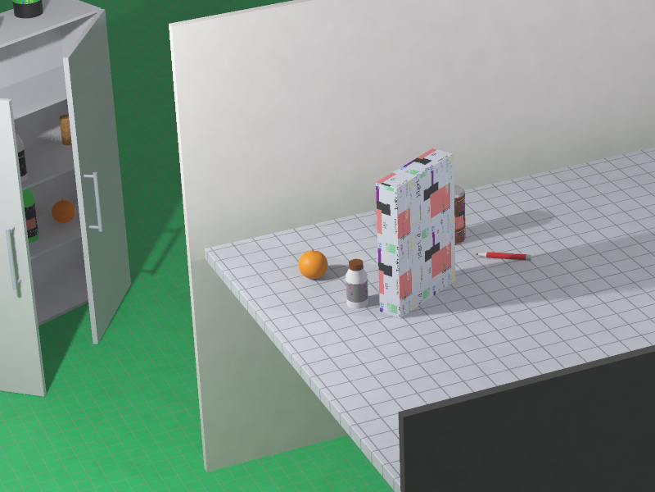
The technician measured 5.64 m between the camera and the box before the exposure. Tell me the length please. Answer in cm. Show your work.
Depth = 564.0 cm (as stated)
Edge pixels: (414, 159), (416, 306)
Size in the image = √((416 - 414)² + (306 - 159)²) = 147 px
Focal length ≈ 2090 px
Real size = depth · size in the image / focal length = 564.0 · 147 / 2090 = 39.7 cm
